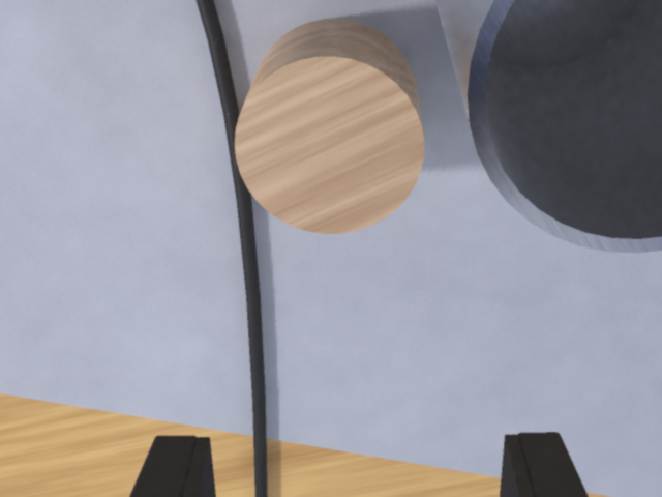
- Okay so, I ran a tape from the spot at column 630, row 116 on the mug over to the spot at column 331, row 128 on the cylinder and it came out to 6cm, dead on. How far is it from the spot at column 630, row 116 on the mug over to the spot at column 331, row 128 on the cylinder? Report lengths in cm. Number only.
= 6
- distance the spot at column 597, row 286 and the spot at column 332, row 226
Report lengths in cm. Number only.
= 8.4
